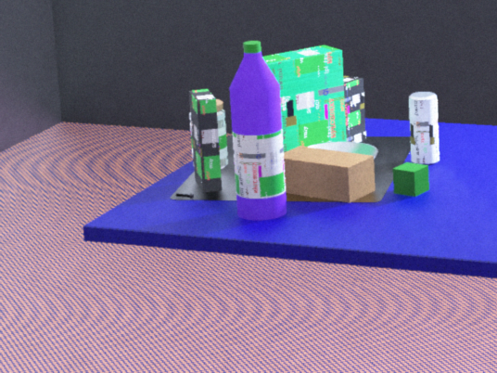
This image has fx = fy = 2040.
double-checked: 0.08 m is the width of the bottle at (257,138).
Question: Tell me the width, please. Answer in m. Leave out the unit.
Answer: 0.08

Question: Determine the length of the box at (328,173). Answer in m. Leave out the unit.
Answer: 0.16

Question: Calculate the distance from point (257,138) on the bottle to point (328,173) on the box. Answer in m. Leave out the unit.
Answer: 0.17

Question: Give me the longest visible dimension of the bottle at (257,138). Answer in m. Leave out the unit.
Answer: 0.3

